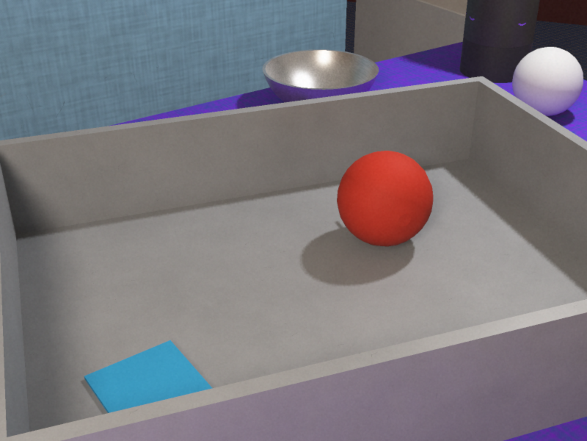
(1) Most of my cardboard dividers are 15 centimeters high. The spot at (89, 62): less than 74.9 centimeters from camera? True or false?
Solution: False.
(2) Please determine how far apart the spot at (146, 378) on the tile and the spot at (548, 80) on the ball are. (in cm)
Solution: About 48.7 centimeters.
